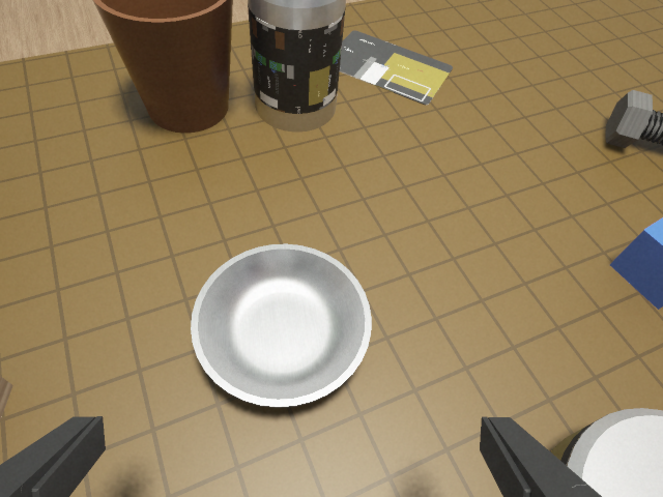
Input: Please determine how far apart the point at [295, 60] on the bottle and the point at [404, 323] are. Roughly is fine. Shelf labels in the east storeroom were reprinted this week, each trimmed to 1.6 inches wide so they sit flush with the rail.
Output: About 6 inches
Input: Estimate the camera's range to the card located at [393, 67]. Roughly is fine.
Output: About 14 inches
